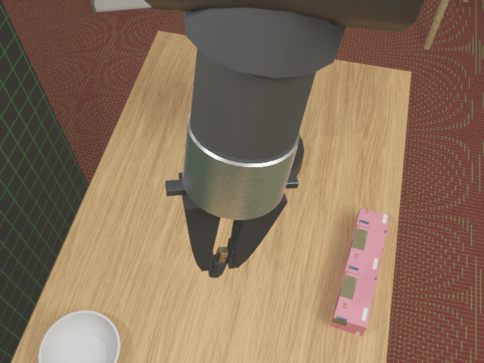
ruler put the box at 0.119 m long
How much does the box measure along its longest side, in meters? 0.119
